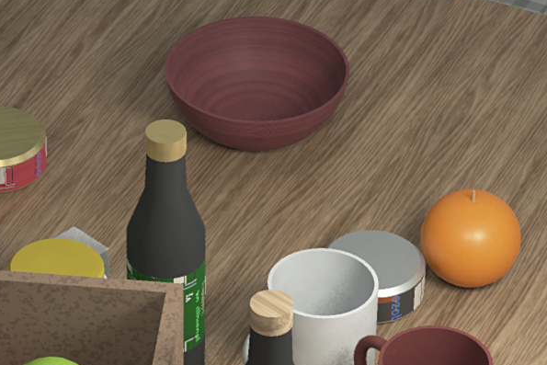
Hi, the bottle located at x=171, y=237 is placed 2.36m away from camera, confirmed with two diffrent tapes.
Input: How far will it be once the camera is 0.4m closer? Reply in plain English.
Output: It works out to 1.96m.
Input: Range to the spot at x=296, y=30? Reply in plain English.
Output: Seen from the camera, the spot at x=296, y=30 lies at a depth of 2.75m.
